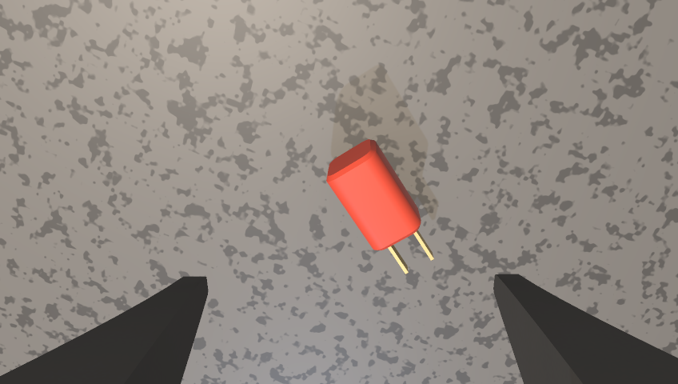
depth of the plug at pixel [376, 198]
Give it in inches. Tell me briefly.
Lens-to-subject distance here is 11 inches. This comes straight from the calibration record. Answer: Using the given value, 11 inches.
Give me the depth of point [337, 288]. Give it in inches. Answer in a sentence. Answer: The camera is 13.3 inches from point [337, 288].
